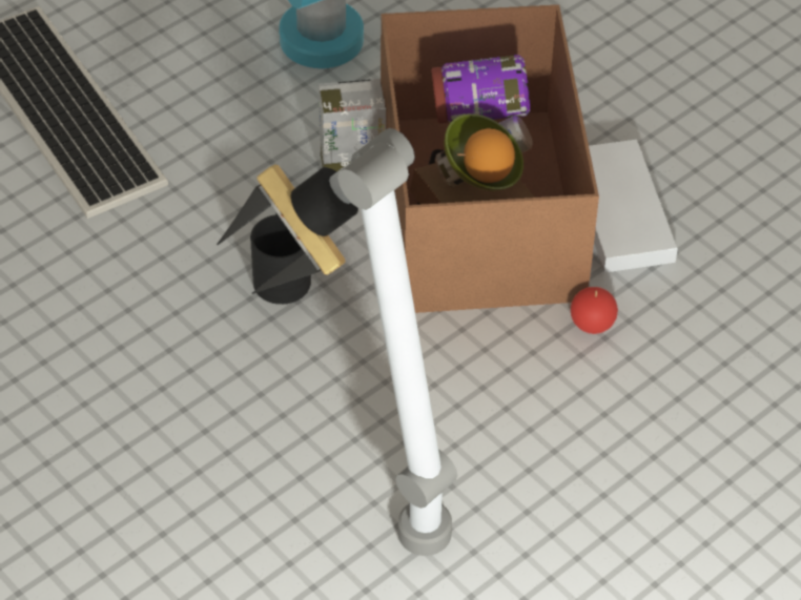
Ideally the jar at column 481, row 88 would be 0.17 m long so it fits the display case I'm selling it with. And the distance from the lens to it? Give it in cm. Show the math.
Physical size: about 13.2 cm
Edges: (434, 95), (527, 84)
Size in the image = sqrt((527 - 434)^2 + (95 - 84)^2) = 94 px
Focal length: about 2210 px
Distance = focal length * physical size / size in the image = 2210 * 13.2 / 94 = 310.3 cm
